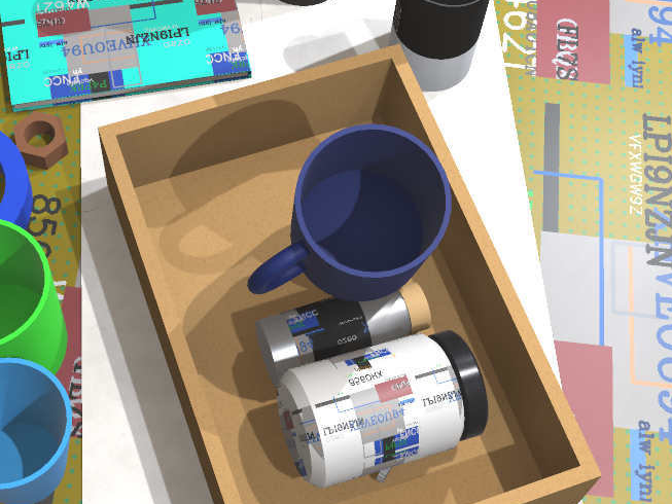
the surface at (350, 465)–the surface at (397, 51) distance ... 27.1 centimeters
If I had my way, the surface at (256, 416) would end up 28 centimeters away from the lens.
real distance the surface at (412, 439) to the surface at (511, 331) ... 9 centimeters
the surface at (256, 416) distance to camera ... 82.2 centimeters
